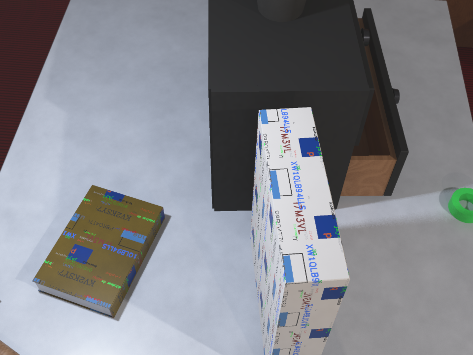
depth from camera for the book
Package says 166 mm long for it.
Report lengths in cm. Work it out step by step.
Actual size ≈ 16.6 cm, as given
Edges: (71, 303), (126, 195)
Apparent size = √((126 − 71)² + (303 − 195)²) = 121 px
Focal length ≈ 580 px
Distance from the camera = focal length × actual size ÷ apparent size = 580 × 16.6 ÷ 121 = 79.6 cm
